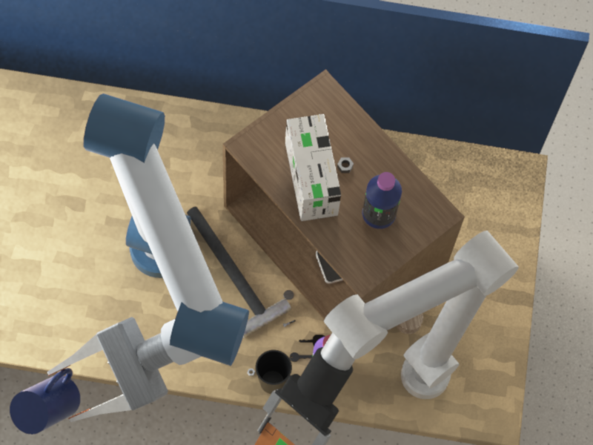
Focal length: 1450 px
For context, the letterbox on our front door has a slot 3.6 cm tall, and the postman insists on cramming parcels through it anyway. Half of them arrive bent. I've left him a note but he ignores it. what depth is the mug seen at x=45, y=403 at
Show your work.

Actual size ≈ 12.5 cm
Endpoints: (13, 421), (77, 387)
Apparent size = √((77 − 13)² + (421 − 387)²) = 72 px
Distance from the camera = focal length × actual size ÷ apparent size = 1450 × 12.5 ÷ 72 = 251.7 cm
